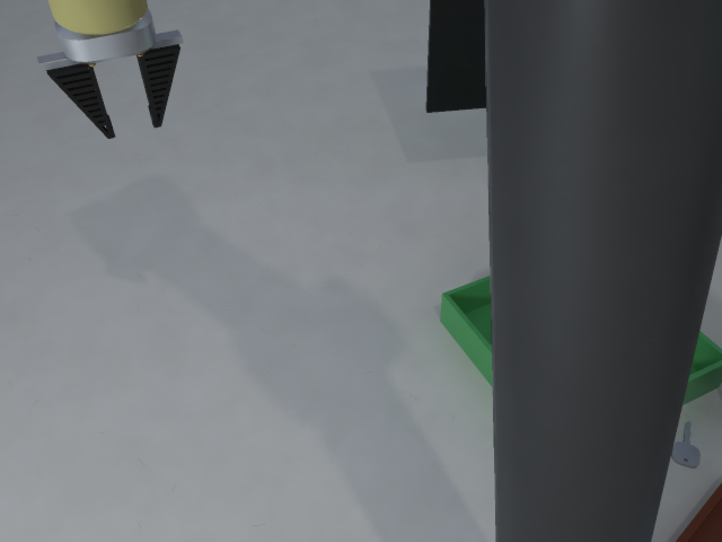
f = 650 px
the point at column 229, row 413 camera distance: 0.719 metres.
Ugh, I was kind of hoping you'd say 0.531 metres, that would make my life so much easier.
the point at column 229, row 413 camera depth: 0.719 metres.
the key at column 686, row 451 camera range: 0.662 metres.
